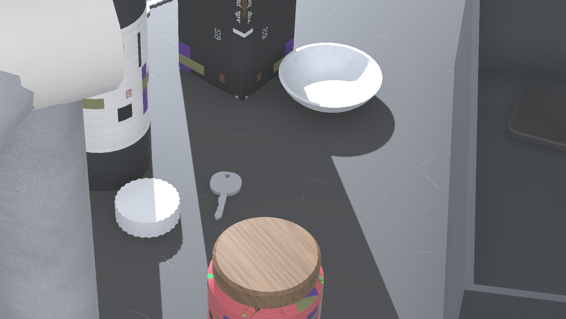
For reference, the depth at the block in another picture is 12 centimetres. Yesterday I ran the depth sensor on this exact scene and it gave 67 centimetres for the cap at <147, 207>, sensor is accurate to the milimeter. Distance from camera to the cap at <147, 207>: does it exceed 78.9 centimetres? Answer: No.
